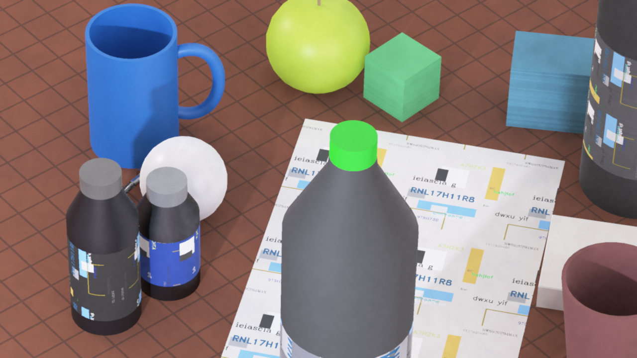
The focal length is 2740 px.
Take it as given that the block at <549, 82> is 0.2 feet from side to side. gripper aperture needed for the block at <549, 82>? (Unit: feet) 0.2 feet
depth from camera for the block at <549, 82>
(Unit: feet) 7 feet
